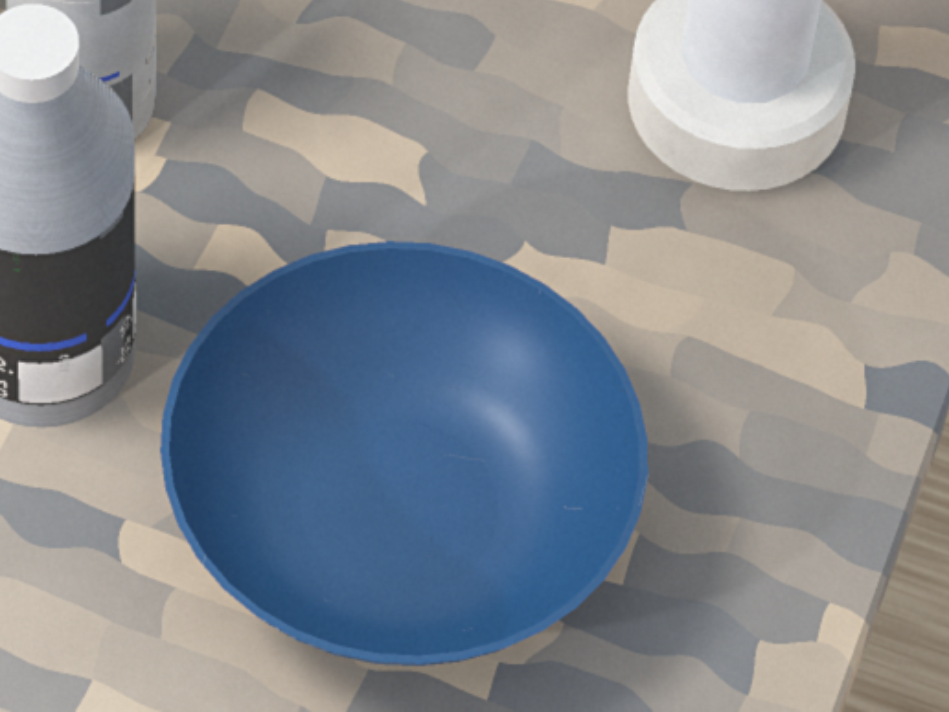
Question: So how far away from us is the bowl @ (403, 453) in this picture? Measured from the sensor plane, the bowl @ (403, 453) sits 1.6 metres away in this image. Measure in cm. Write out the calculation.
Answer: Depth ≈ 160.0 cm (as stated)
So the depth is 160.0 cm.
